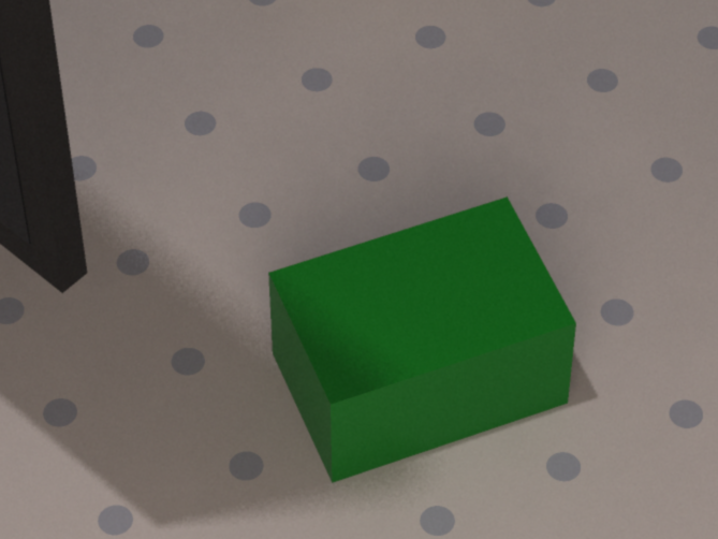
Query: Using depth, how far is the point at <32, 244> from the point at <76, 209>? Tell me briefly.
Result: Looks like 17mm.
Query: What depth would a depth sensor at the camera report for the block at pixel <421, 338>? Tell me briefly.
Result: 704mm from the camera.
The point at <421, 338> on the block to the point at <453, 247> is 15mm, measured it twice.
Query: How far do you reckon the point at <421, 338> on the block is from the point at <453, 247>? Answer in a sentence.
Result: It's 15mm.
